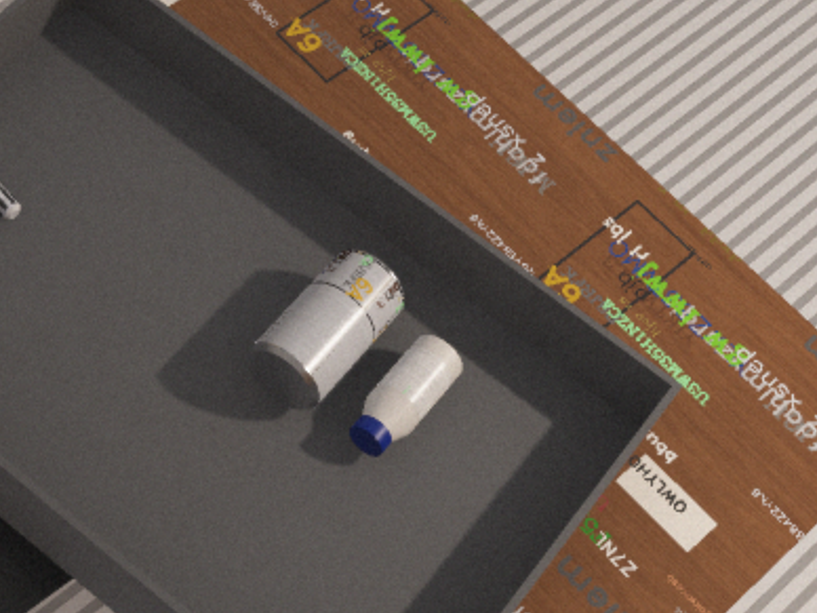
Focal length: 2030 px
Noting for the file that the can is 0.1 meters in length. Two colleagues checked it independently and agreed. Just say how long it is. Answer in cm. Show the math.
Physical size ~ 10.0 cm, as given
No estimate is needed, so the answer is 10.0 cm.
